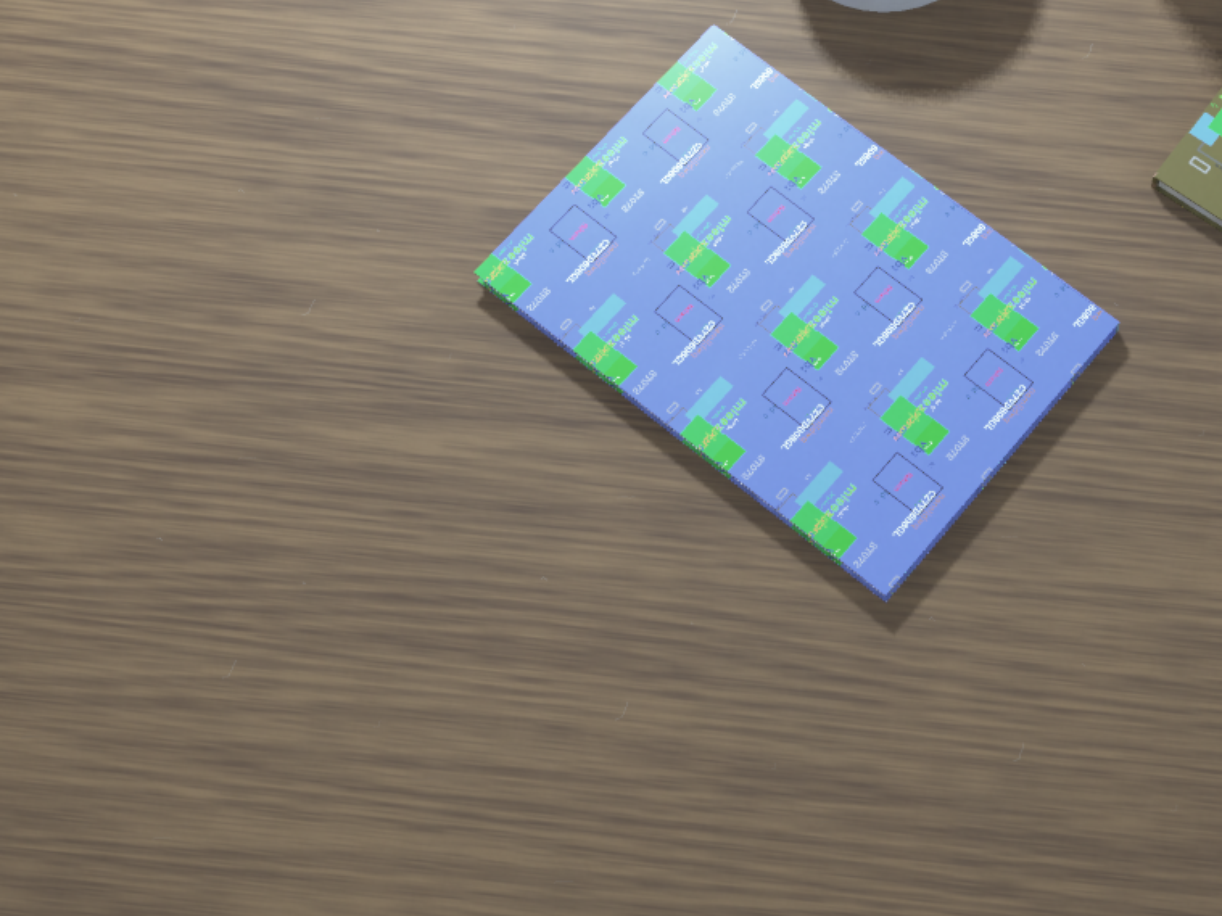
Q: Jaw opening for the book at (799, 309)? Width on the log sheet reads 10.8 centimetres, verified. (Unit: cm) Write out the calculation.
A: Actual span ≈ 10.8 cm, as given
There's nothing to calculate: the width is 10.8 cm.
